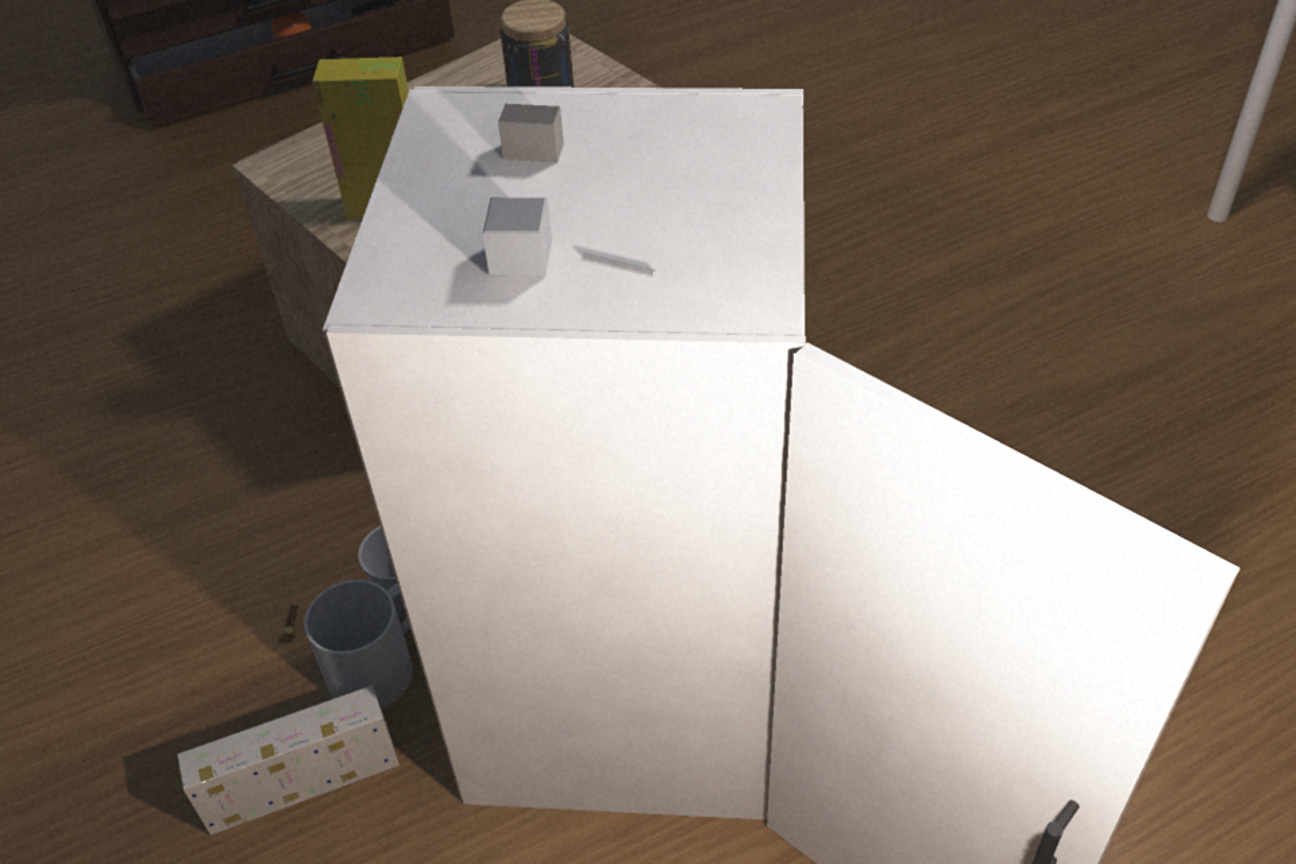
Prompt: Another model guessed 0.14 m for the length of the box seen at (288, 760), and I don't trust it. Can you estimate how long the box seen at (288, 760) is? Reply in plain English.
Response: It's 0.19 m long.

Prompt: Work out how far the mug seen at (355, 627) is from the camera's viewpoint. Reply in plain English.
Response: That's 1.41 m.

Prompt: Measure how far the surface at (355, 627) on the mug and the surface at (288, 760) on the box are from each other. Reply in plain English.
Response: roughly 0.19 m

